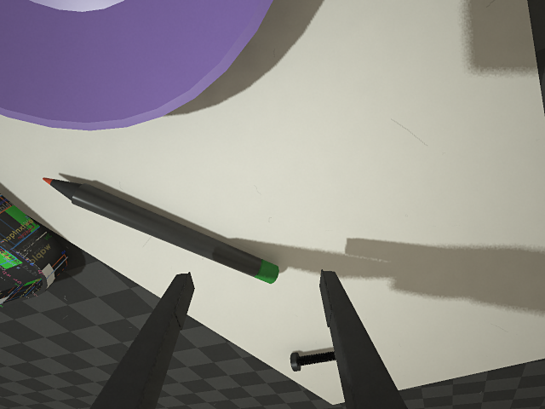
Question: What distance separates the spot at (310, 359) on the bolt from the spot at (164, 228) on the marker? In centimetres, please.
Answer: approximately 18.5 cm

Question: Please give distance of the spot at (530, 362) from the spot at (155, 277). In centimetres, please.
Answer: approximately 35.8 cm

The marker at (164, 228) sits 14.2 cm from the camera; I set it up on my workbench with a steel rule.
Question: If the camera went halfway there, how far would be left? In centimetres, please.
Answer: 7.1 cm

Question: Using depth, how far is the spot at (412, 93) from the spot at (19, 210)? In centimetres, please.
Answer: approximately 22.4 cm

